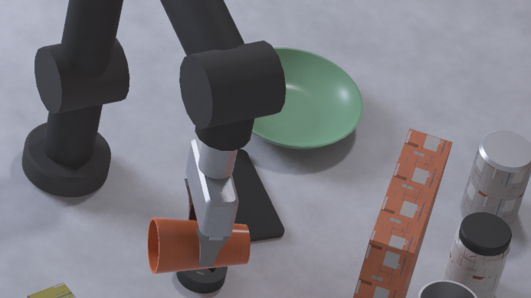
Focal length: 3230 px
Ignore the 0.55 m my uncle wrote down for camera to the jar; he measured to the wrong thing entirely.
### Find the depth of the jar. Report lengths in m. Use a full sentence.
In camera coordinates, the jar has a depth of 3.94 m.

